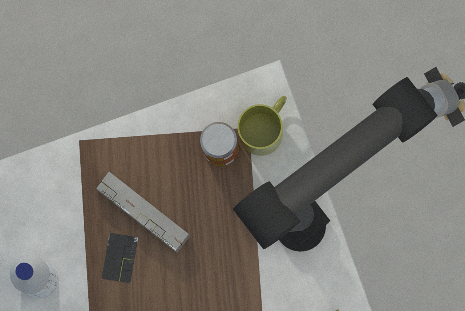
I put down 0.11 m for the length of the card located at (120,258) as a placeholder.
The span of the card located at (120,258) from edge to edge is 0.05 m.
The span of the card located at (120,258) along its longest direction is 0.09 m.
